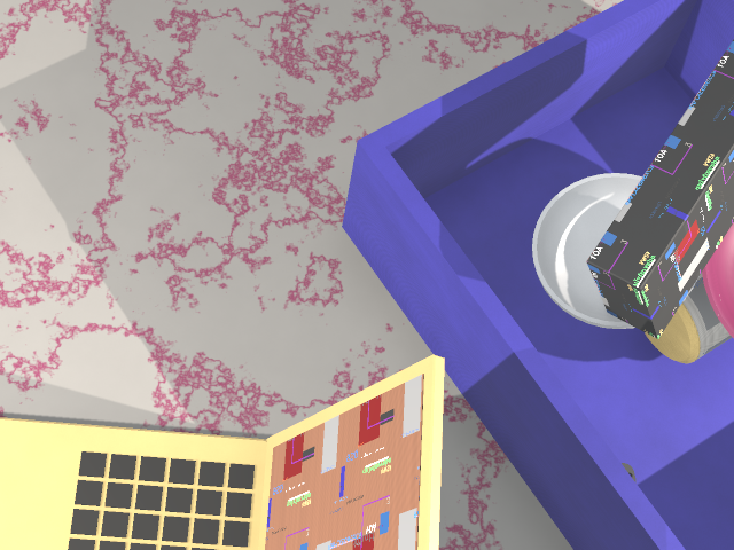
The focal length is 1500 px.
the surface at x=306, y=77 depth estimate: 111.3 cm
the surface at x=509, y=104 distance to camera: 102.2 cm
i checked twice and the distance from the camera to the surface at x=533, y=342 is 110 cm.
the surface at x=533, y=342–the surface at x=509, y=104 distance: 17.5 cm
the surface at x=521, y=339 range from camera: 96.2 cm
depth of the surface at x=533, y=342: 110 cm
